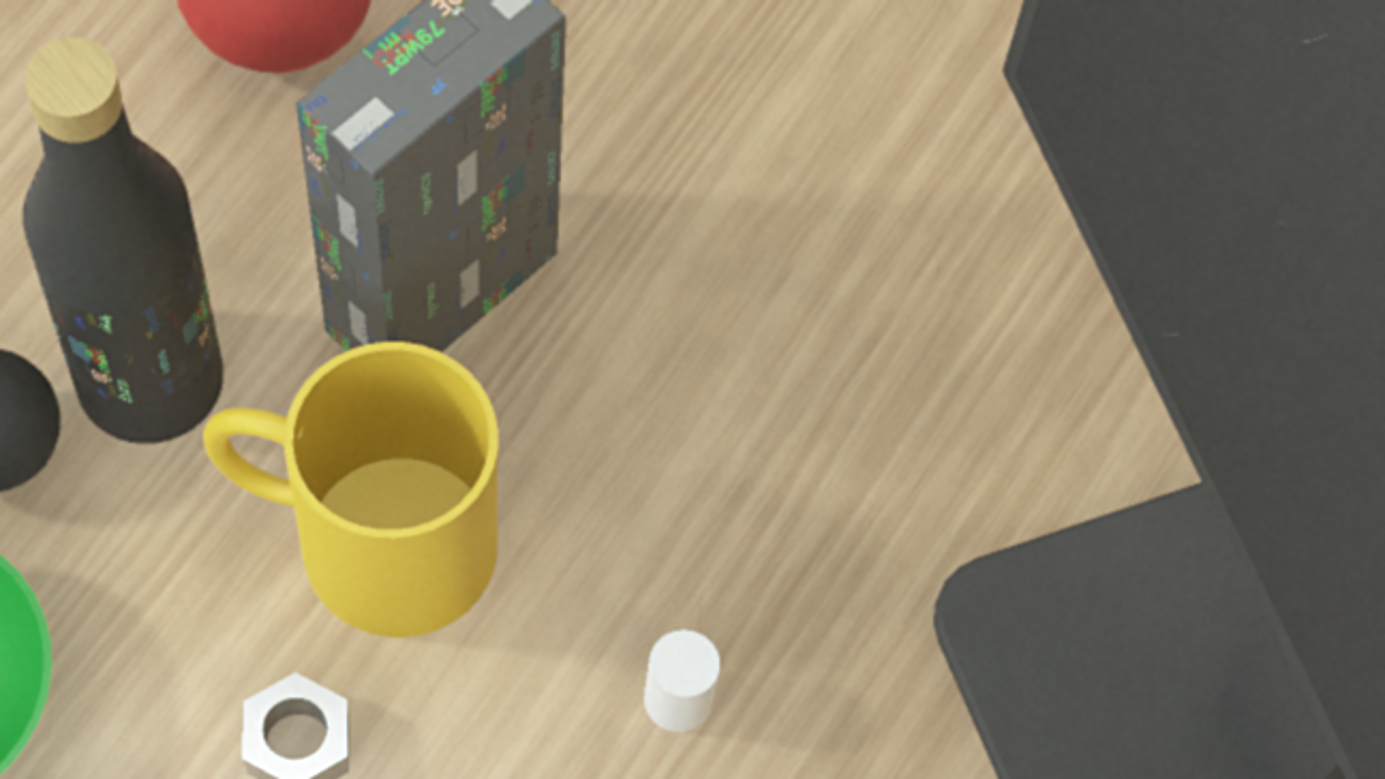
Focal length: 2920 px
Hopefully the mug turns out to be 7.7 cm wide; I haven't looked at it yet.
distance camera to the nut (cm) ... 110.2
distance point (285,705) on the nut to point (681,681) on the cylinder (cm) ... 15.1
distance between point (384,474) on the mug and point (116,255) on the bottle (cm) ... 17.3
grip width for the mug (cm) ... 8.7
